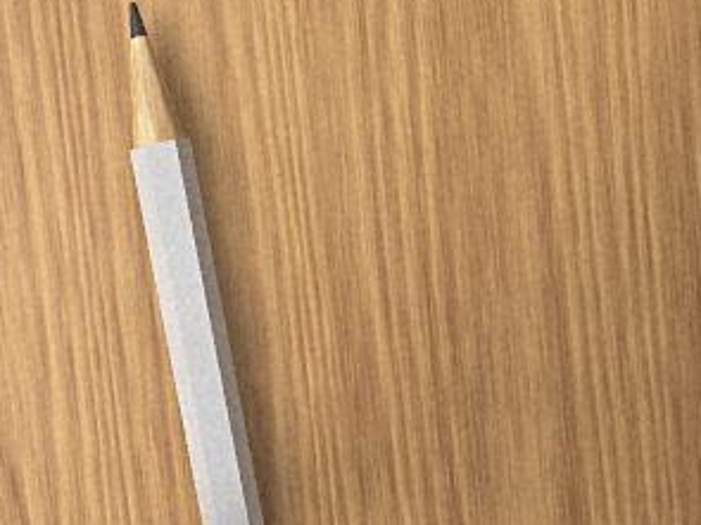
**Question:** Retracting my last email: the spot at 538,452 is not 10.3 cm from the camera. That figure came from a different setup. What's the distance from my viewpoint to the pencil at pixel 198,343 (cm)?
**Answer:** 15.7

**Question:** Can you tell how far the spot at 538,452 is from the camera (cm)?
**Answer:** 17.7

